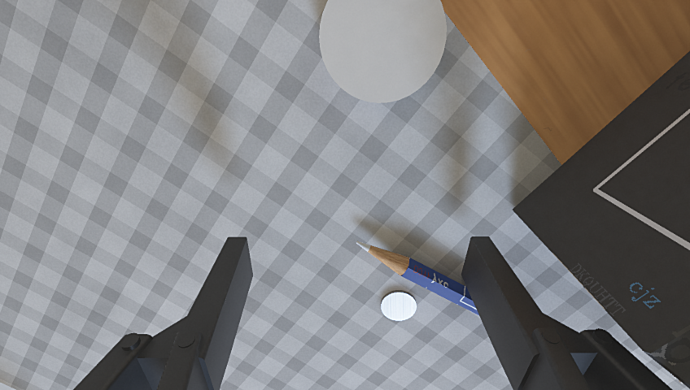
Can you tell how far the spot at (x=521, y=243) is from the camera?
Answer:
15.9 cm
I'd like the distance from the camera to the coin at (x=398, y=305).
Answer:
17.4 cm
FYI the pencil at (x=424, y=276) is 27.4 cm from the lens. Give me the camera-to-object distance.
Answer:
27.4 cm
